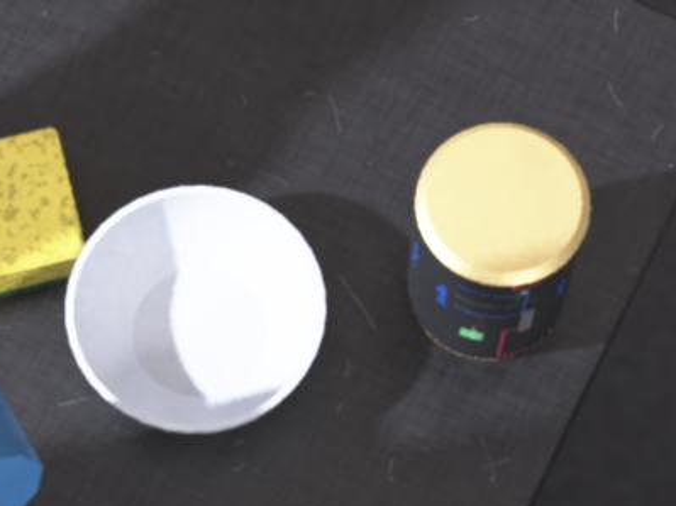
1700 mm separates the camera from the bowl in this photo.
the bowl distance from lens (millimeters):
1700
